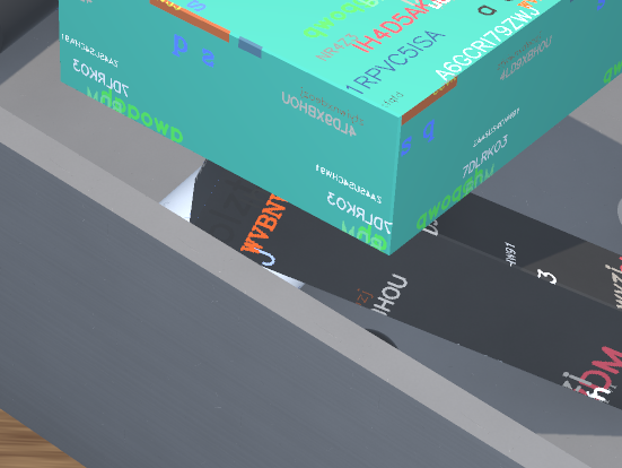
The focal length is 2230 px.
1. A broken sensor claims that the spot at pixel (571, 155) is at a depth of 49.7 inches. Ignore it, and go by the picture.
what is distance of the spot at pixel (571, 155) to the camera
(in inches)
39.7 inches
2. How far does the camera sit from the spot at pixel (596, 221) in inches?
38.7 inches
